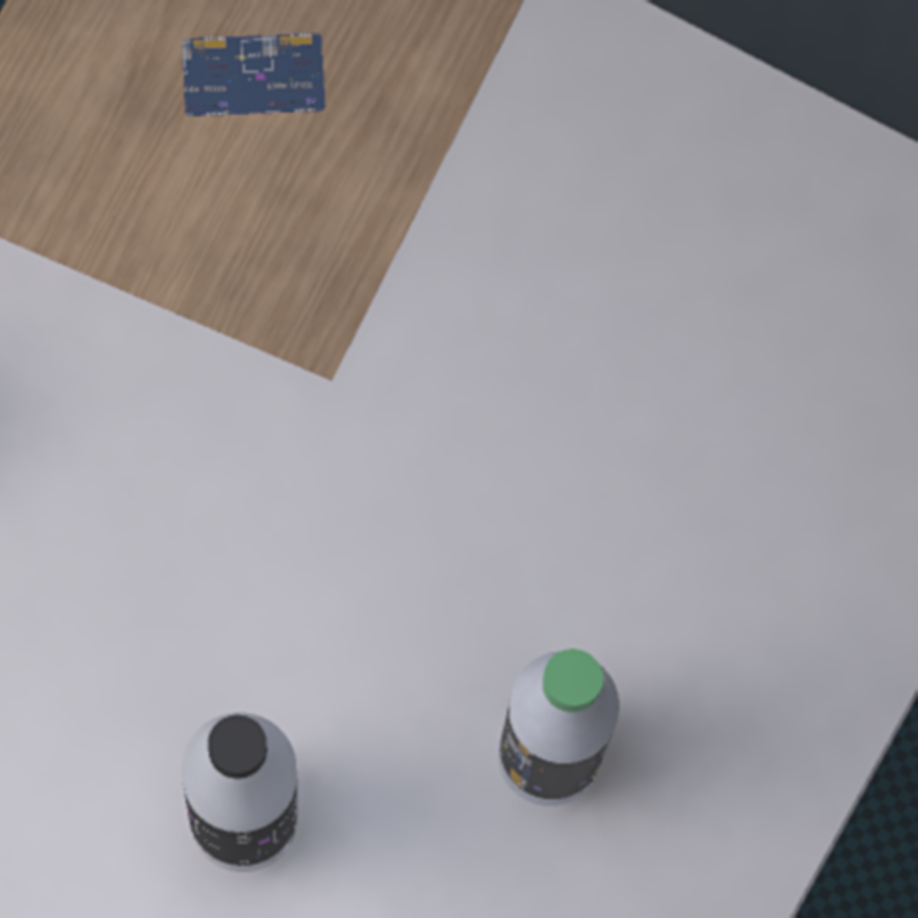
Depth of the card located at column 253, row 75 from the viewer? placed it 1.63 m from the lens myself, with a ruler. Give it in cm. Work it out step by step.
Distance = 163.0 cm (from the question)
So the depth is 163.0 cm.
